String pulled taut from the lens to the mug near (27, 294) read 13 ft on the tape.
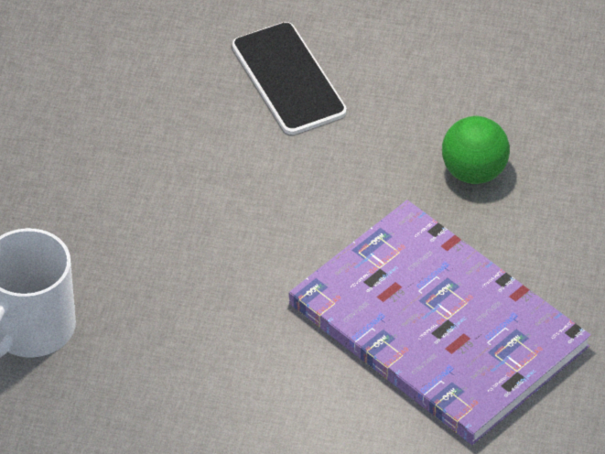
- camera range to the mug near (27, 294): 13 ft
